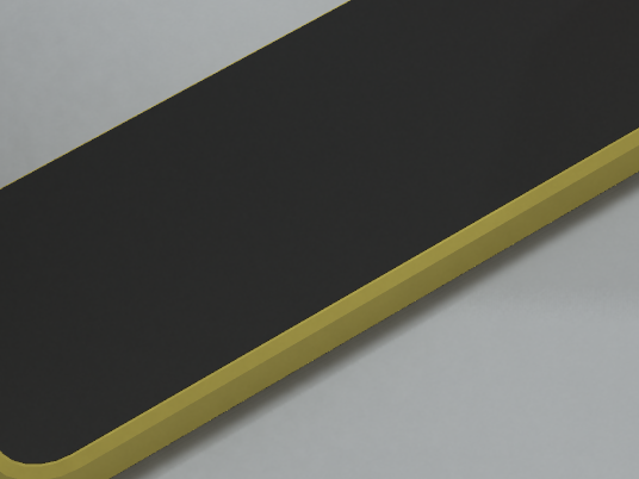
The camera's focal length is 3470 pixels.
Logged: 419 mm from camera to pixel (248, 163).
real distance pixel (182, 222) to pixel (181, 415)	32 mm
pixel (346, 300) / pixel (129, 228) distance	32 mm
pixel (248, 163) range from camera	419 mm
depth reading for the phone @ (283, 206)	411 mm
